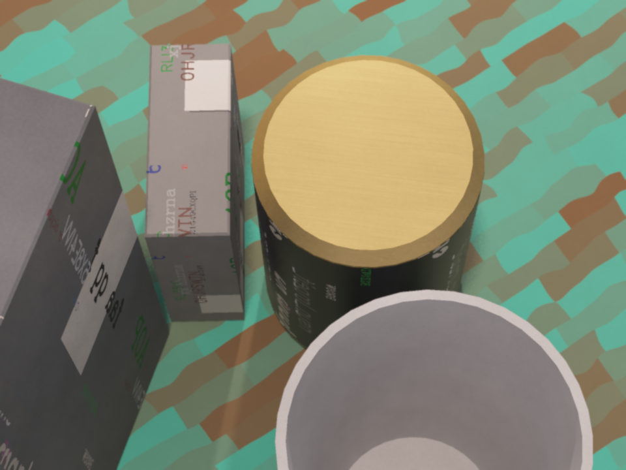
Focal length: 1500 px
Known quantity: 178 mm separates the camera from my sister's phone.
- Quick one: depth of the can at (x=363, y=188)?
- 466 mm
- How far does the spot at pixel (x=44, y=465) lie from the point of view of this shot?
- 447 mm
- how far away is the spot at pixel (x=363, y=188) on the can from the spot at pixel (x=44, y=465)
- 128 mm
